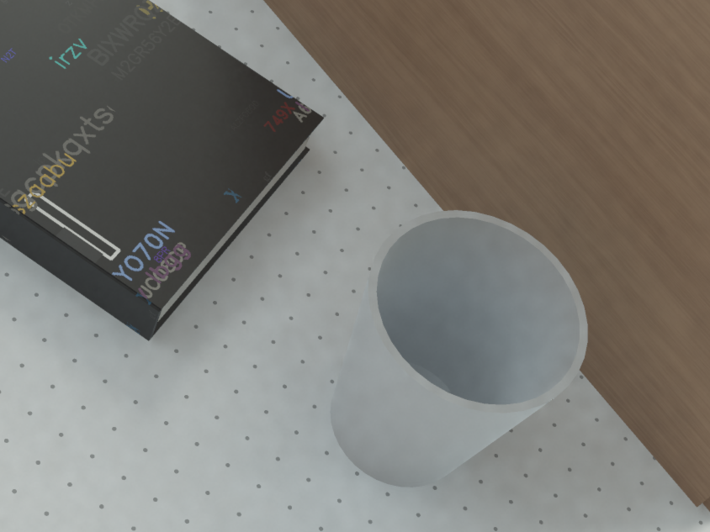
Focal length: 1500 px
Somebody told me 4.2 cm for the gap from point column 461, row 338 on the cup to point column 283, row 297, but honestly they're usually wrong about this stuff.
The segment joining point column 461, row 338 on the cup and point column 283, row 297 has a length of 7.4 cm.
